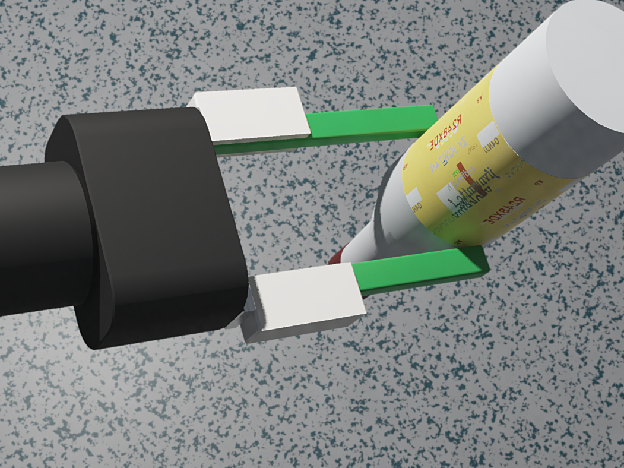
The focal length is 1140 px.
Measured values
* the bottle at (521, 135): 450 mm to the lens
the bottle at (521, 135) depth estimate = 450 mm
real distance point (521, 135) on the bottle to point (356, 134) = 93 mm
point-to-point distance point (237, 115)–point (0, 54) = 1523 mm
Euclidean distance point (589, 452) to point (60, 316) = 866 mm
